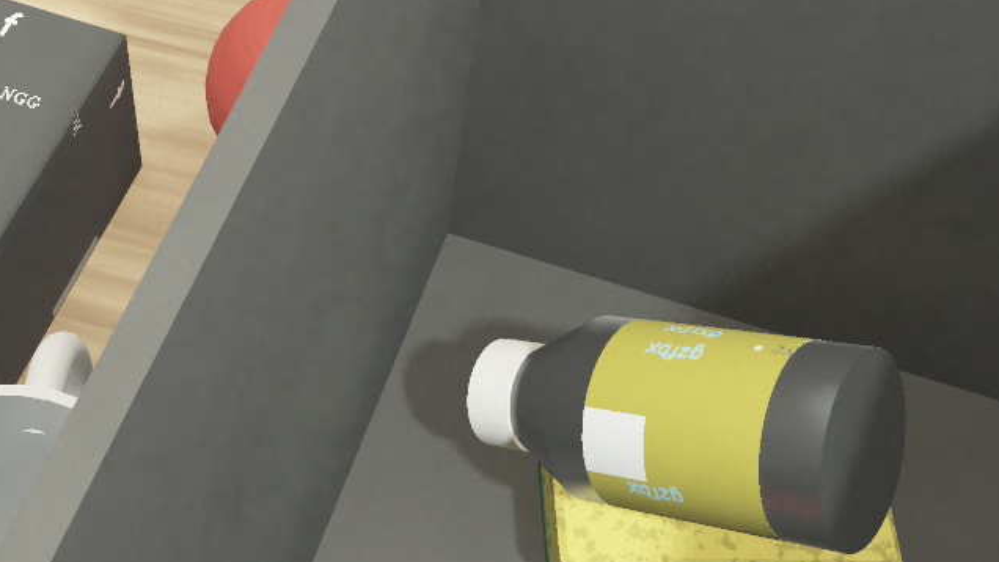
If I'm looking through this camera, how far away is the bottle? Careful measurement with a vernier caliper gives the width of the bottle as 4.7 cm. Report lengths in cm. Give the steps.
Physical size ≈ 4.7 cm (your figure)
Endpoints: (673, 518), (697, 326)
Size in pixels = √((697 − 673)² + (518 − 326)²) = 193 px
Focal length ≈ 1590 px
Depth = focal length × physical size ÷ size in pixels = 1590 × 4.7 ÷ 193 = 38.7 cm
